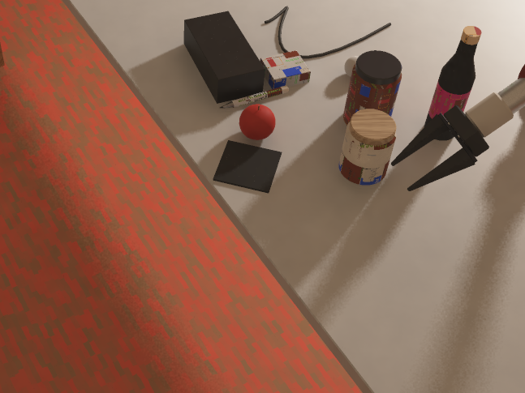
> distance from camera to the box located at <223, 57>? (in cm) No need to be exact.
164cm.
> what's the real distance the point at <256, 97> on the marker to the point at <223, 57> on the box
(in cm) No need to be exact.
10cm.
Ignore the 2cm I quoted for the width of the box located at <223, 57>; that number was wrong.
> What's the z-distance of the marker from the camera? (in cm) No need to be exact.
164cm.
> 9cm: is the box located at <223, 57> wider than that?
Yes.
